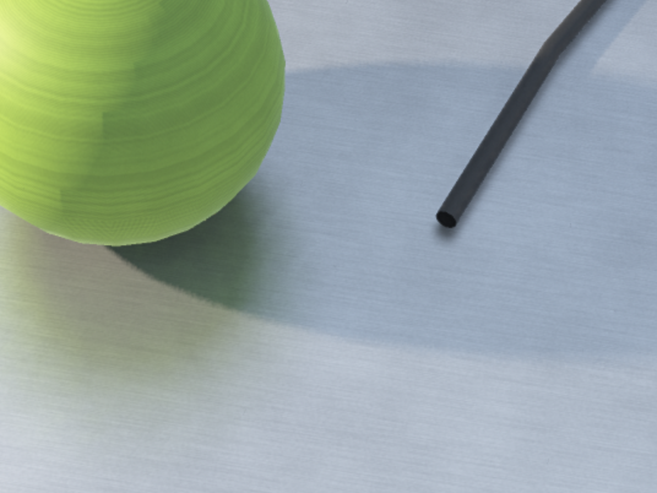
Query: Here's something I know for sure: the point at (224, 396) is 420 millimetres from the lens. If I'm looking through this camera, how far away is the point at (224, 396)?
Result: 420 millimetres
